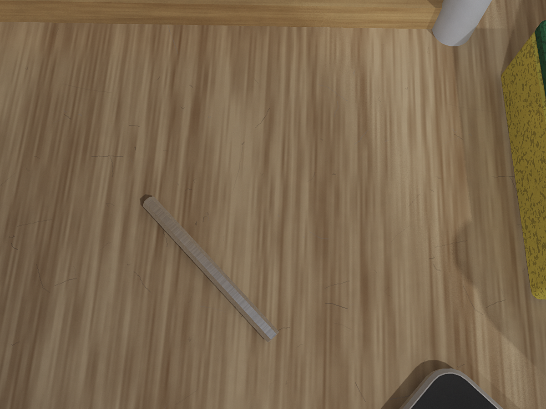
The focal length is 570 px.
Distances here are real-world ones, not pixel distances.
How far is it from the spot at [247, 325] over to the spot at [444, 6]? 16.3 cm.
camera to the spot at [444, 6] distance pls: 25 cm.
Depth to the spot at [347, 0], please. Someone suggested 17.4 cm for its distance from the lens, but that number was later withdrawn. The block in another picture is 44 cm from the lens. 25.4 cm.
